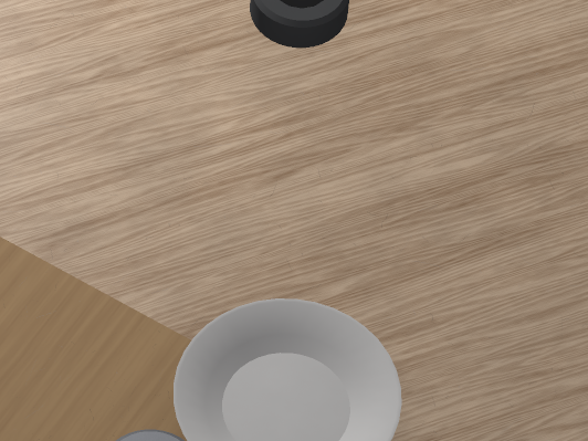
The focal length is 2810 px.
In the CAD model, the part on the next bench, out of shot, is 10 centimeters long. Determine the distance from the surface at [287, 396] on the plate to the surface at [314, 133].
approx. 25 centimeters
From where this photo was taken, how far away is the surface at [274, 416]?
approx. 212 centimeters
